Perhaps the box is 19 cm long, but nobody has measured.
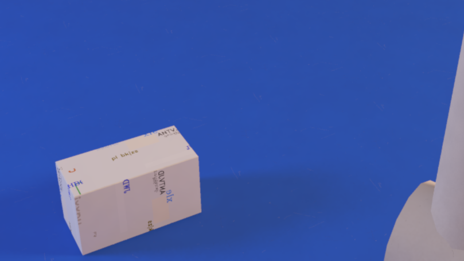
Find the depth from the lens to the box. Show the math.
Physical size: about 14.8 cm
Edge pixels: (63, 210), (198, 168)
Size in pixels = sqrt((198 - 63)^2 + (210 - 168)^2) = 141 px
Focal length: about 810 px
Depth = focal length * physical size / size in pixels = 810 * 14.8 / 141 = 85.0 cm
